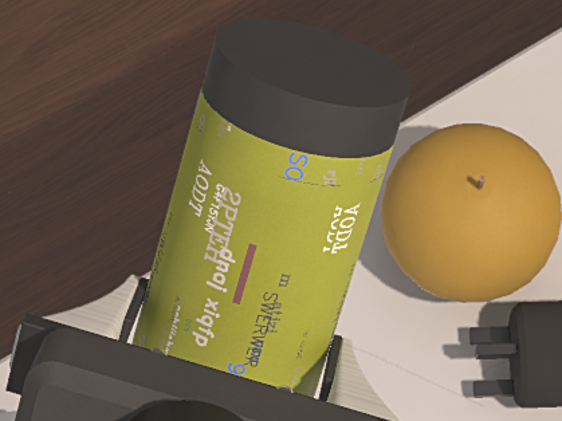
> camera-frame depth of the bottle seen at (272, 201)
Its depth is about 60.3 centimeters.
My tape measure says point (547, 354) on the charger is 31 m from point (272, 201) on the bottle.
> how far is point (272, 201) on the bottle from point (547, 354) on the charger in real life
About 31.4 centimeters, going by the photo. Is 31 m a typo?
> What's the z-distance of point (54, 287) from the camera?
Around 159.8 centimeters.
